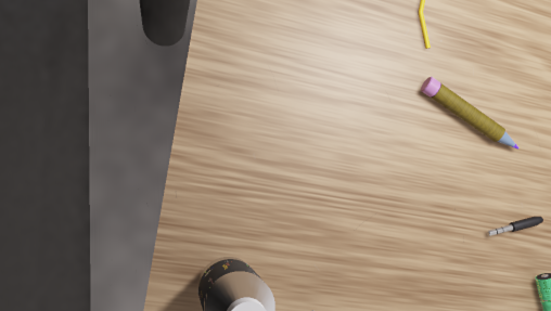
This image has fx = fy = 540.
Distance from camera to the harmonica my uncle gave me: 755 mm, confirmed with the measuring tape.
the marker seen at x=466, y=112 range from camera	538 mm
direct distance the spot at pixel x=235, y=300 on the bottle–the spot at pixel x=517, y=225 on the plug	331 mm
